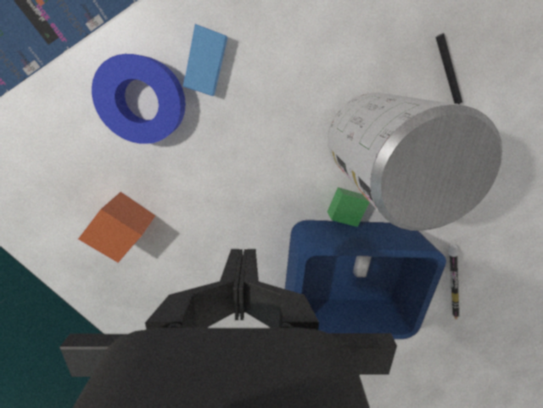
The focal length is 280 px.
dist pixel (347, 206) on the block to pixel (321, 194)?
Roughly 0.028 m.

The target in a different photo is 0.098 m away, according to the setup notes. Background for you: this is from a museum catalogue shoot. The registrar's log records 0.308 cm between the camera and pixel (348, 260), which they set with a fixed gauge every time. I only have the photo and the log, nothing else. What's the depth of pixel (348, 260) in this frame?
About 0.308 m, going by the photo. Is 0.308 cm a typo?

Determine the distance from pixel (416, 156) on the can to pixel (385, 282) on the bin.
0.218 m

